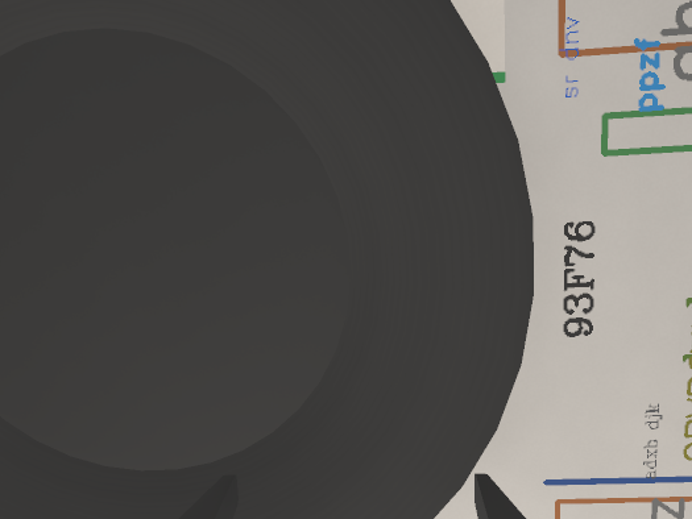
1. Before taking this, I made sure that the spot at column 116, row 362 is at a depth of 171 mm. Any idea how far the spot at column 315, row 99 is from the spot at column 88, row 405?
109 mm
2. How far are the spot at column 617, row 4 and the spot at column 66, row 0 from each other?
133 mm
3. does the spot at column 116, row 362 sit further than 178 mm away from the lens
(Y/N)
N
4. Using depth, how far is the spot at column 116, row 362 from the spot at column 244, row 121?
78 mm
